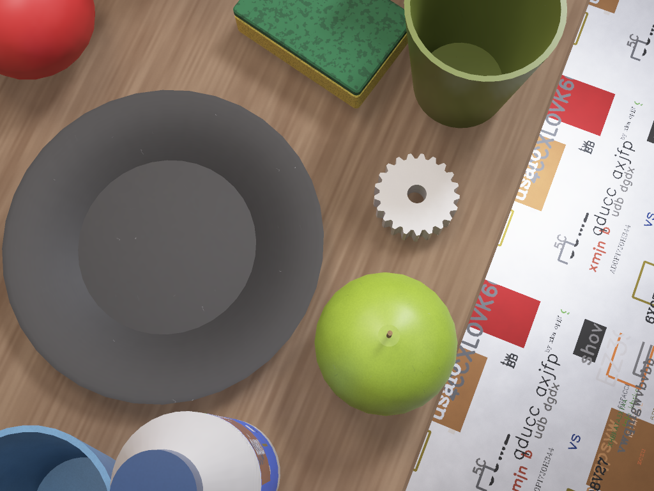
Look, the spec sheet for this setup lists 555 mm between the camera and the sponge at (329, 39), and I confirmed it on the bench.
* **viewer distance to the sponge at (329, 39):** 555 mm
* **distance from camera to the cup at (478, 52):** 579 mm
